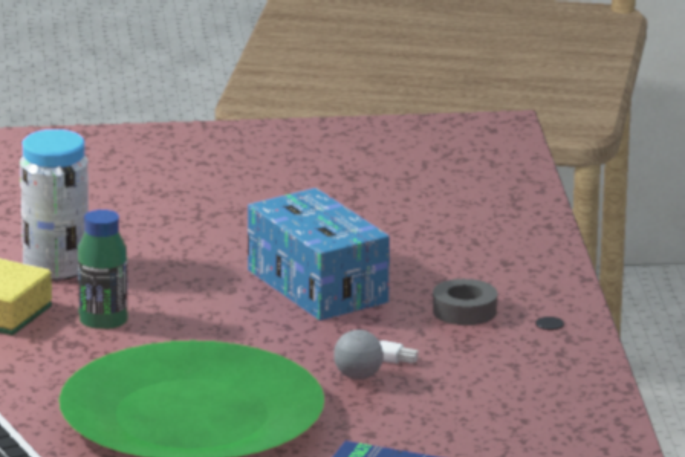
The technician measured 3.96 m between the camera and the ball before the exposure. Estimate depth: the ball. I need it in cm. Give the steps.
Depth = 396.0 cm (from the question)
Answer: 396.0 cm
